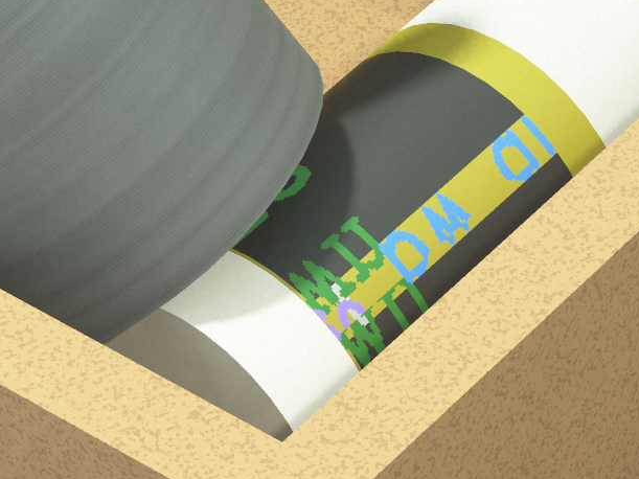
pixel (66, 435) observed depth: 66 centimeters
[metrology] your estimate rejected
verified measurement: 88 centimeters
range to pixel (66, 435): 88 centimeters
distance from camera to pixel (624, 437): 94 centimeters
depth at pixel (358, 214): 96 centimeters
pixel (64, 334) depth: 89 centimeters
